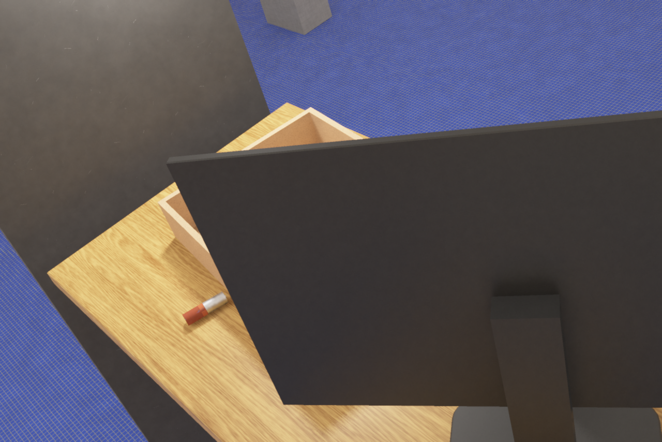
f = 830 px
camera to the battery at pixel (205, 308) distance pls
116.5 cm
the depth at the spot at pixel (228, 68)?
155.9 cm
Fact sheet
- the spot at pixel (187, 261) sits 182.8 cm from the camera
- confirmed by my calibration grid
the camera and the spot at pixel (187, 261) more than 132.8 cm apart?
yes
